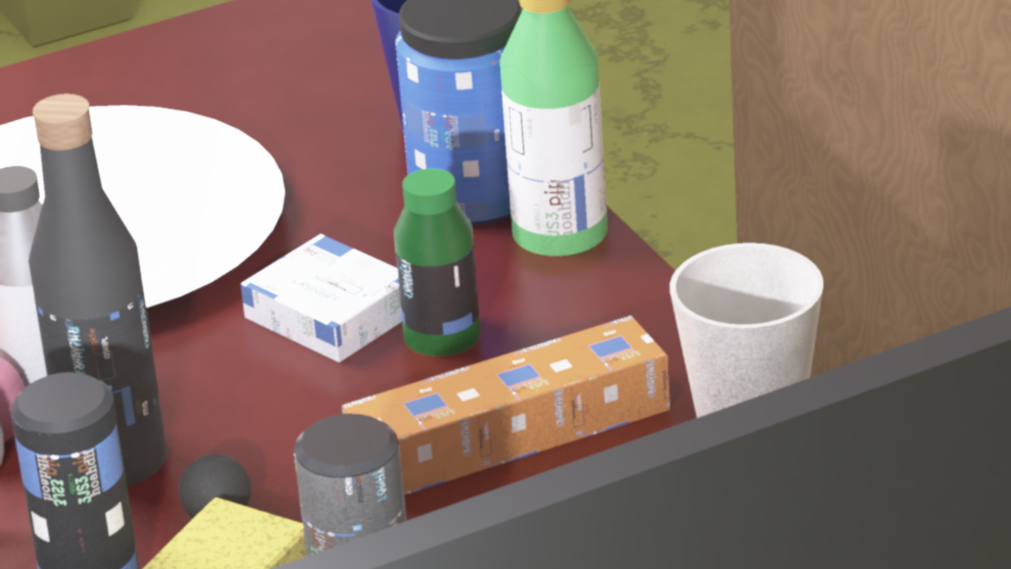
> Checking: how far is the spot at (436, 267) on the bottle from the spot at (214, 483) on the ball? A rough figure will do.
A straight line from the spot at (436, 267) on the bottle to the spot at (214, 483) on the ball would be 0.2 m long.
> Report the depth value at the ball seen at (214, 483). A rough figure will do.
Relative to the camera, the ball seen at (214, 483) sits at a depth of 2 m.
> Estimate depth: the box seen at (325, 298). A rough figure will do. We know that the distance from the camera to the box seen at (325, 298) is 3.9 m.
The box seen at (325, 298) has a depth from the camera of 3.9 m.
